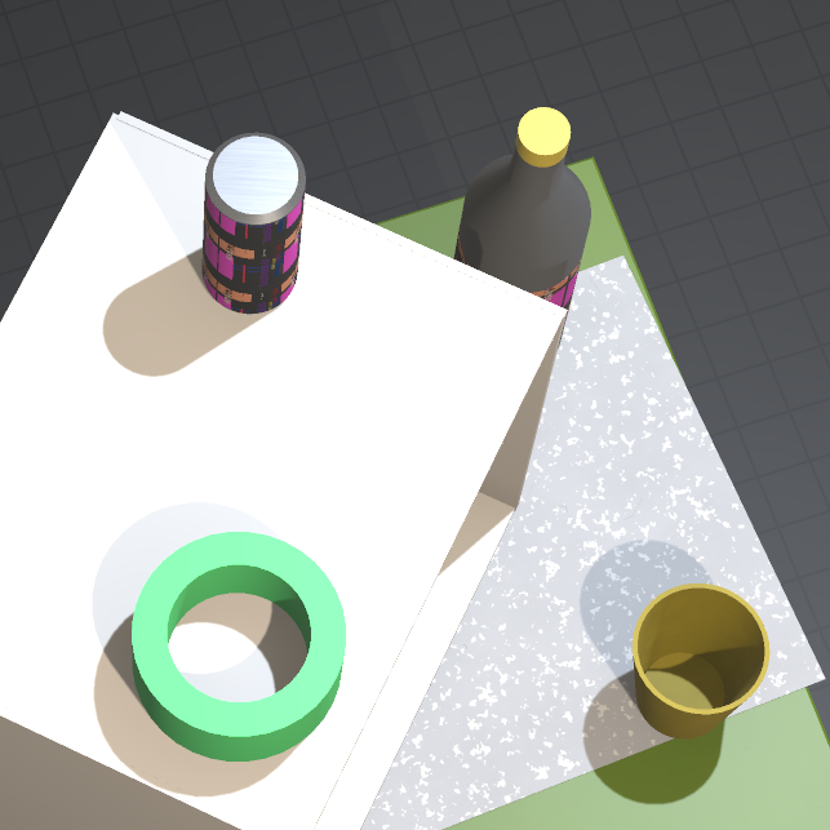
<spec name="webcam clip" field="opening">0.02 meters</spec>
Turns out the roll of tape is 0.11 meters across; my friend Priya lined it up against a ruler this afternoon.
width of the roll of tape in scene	0.11 meters.
